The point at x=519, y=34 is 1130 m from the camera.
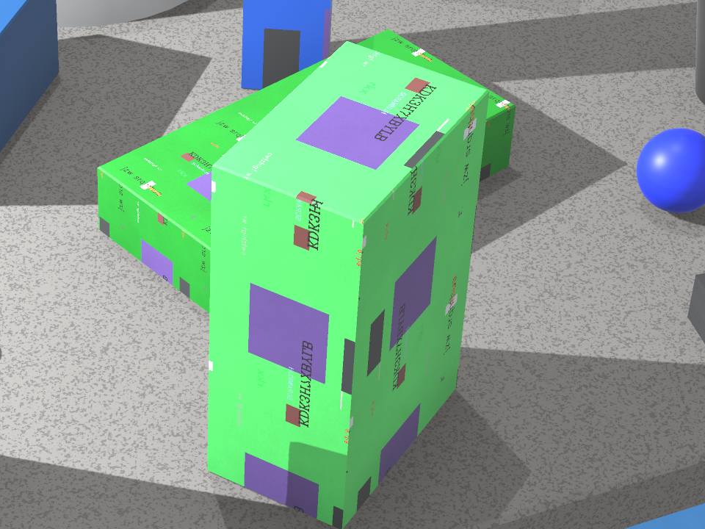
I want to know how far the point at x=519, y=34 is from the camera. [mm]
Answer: Roughly 1130 millimetres. The 1130 m figure must have the wrong number or unit.
